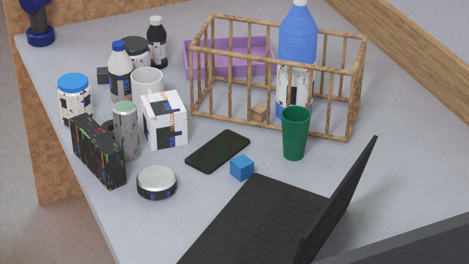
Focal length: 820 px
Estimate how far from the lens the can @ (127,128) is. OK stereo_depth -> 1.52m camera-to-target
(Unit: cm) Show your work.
Depth = 152.0 cm (from the question)
There's nothing to calculate: the depth is 152.0 cm.
